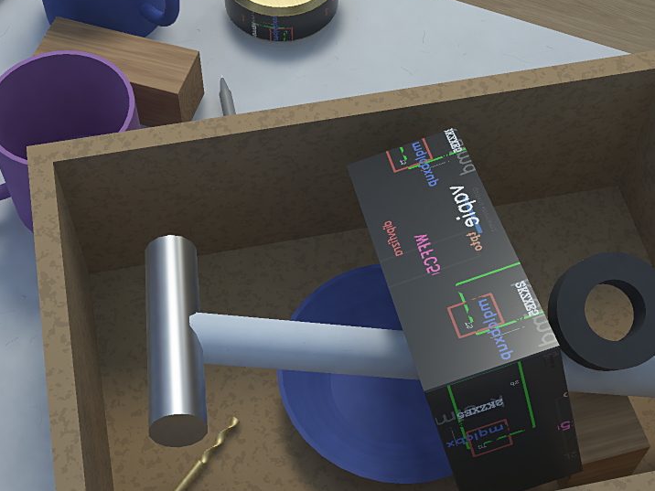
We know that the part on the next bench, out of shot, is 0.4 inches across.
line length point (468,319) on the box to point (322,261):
8.3 inches
